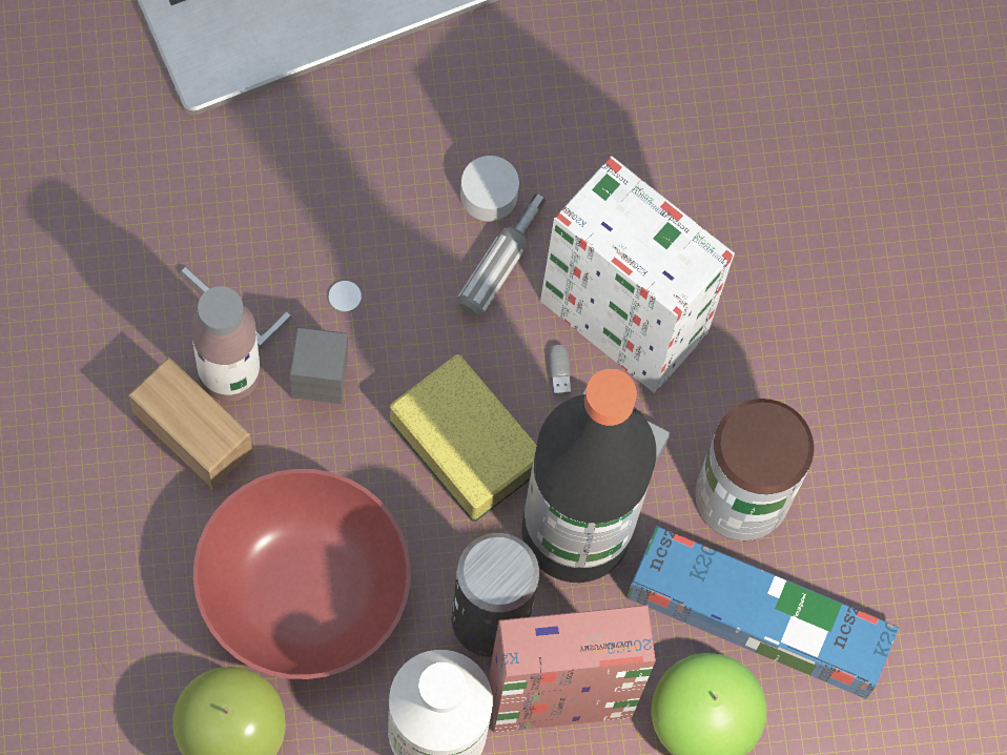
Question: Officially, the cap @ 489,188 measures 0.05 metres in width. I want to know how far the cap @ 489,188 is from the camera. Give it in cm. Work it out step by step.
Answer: Real span = 5.0 cm (given)
Edges: (460, 188), (517, 188)
Span in pixels = 517 − 460 = 57 px
Focal length ≈ 2910 px
Depth = focal length × real span / span in pixels = 2910 × 5.0 / 57 = 255.3 cm
